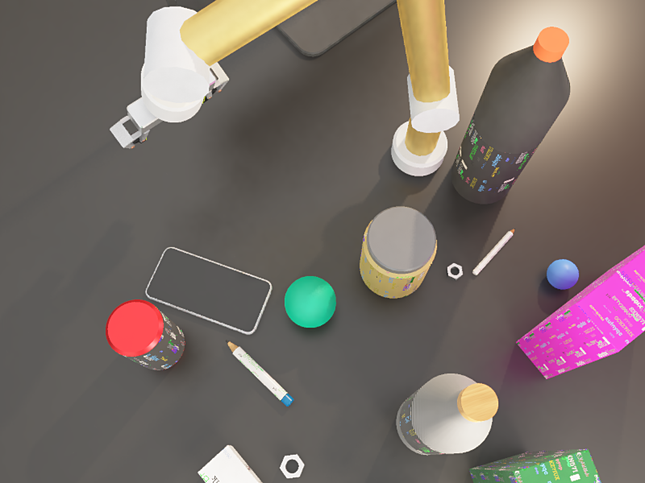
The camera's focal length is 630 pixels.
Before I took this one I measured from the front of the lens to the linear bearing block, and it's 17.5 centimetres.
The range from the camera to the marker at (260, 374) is 80.6 centimetres.
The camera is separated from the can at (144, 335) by 71.4 centimetres.
